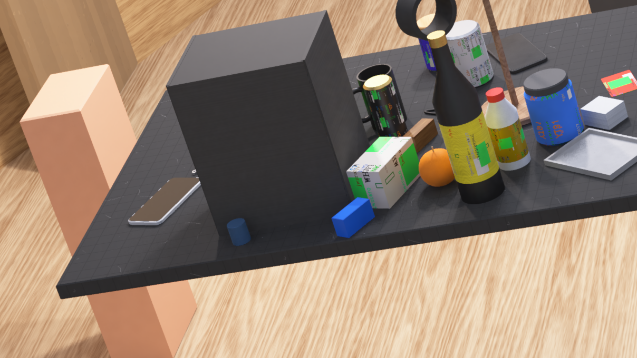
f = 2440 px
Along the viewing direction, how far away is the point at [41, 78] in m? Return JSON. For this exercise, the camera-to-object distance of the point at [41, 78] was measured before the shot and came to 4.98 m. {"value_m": 4.98}
